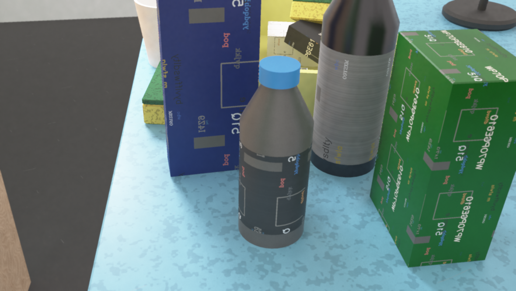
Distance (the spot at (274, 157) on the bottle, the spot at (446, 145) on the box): 12 centimetres
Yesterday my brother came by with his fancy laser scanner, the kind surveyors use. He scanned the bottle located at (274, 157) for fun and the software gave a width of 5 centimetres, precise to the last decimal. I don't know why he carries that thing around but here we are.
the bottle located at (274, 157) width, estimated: 5 centimetres
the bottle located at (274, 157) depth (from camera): 36 centimetres
